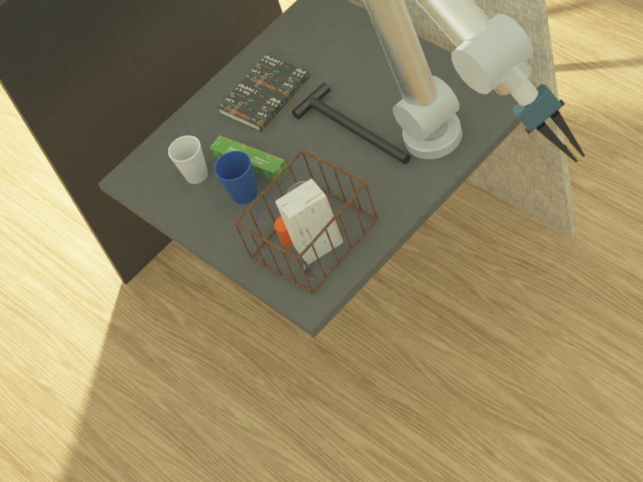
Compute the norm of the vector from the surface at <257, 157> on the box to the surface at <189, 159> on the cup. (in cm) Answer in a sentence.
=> The segment joining the surface at <257, 157> on the box and the surface at <189, 159> on the cup has a length of 16 cm.
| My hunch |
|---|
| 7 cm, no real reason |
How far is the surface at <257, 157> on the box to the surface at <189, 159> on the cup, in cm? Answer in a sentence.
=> Between the surface at <257, 157> on the box and the surface at <189, 159> on the cup, the distance is 16 cm.
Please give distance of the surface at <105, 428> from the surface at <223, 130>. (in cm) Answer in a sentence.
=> The direct distance between the surface at <105, 428> and the surface at <223, 130> works out to 90 cm.
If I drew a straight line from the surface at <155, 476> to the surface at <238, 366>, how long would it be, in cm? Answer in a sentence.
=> The straight-line distance between the surface at <155, 476> and the surface at <238, 366> is 37 cm.
